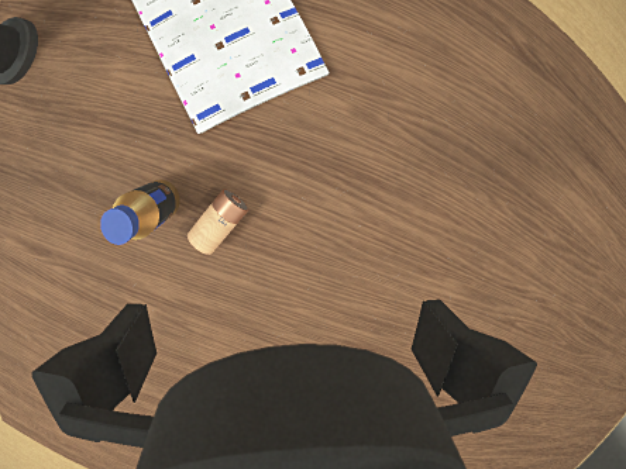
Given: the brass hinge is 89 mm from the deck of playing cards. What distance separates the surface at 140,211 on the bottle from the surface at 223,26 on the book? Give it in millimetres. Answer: I get 196 mm.
